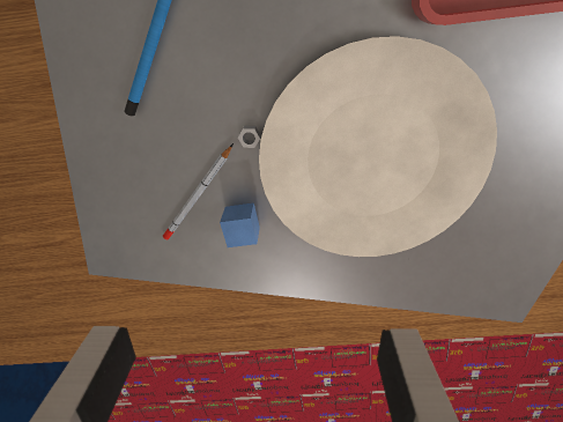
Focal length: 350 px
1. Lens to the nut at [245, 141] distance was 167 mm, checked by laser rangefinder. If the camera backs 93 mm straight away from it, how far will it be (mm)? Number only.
260
